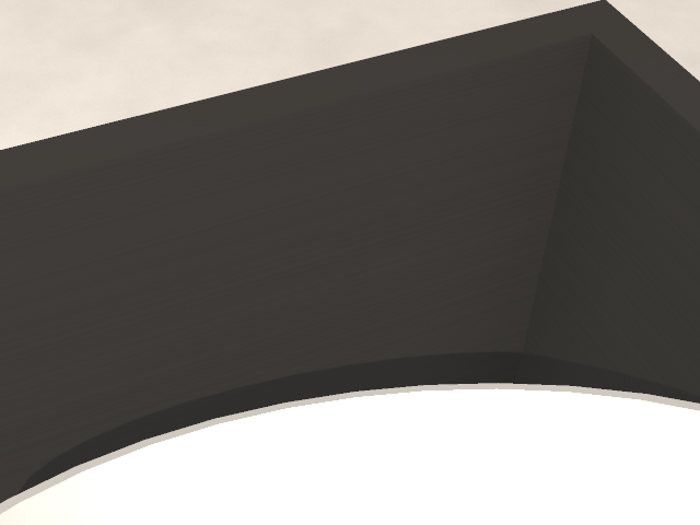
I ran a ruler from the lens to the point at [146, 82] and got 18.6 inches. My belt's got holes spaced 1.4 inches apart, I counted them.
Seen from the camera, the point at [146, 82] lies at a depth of 18.6 inches.
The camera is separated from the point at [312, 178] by 8.6 inches.
